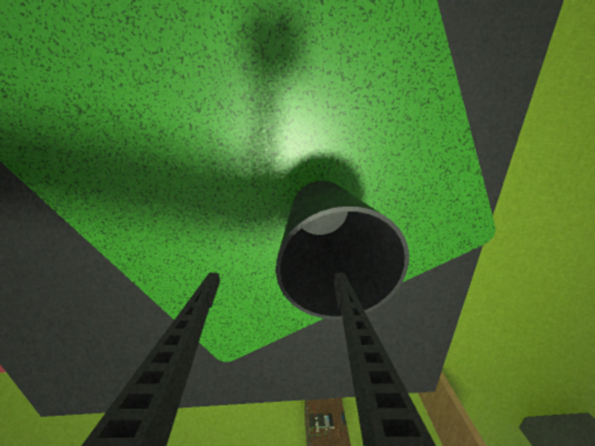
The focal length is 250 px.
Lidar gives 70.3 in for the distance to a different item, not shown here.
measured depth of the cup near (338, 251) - 9.7 in.
